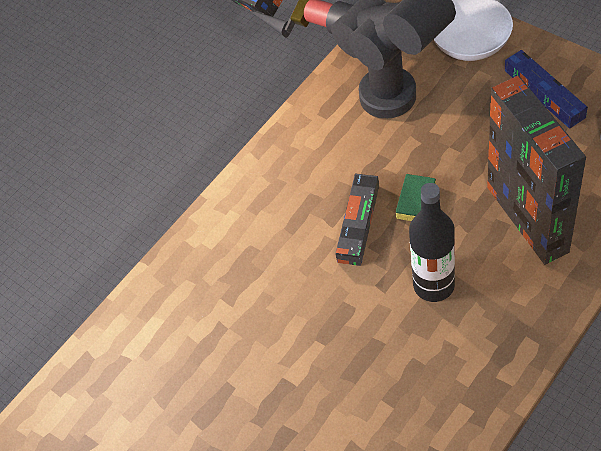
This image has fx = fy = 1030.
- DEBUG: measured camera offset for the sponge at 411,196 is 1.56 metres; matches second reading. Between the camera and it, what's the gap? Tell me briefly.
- The z-distance from the camera to the sponge at 411,196 is 1.56 metres.
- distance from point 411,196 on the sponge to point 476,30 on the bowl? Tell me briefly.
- Point 411,196 on the sponge and point 476,30 on the bowl are 0.37 metres apart.
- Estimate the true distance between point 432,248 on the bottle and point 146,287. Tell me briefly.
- Point 432,248 on the bottle and point 146,287 are 0.46 metres apart.
